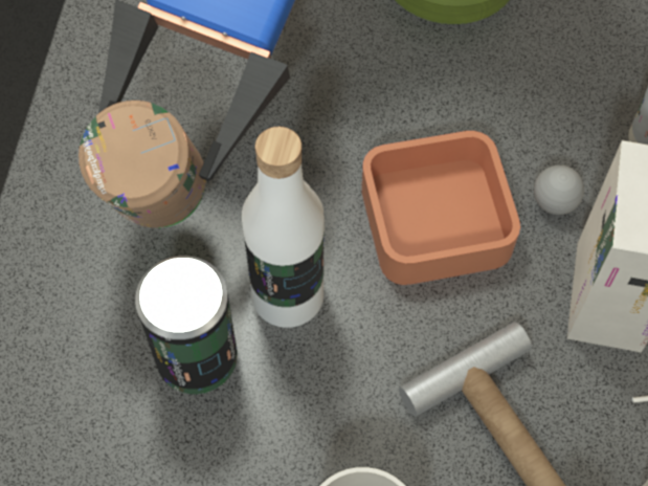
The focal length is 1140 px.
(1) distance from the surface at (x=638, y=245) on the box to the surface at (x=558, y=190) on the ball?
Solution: 0.174 meters
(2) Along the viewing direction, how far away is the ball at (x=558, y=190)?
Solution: 0.957 meters
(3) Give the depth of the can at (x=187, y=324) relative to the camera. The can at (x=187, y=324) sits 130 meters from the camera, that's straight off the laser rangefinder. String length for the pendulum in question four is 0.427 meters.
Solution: Roughly 0.81 meters. The 130 meters figure must have the wrong number or unit.
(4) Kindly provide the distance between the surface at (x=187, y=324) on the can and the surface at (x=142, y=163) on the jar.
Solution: 0.117 meters
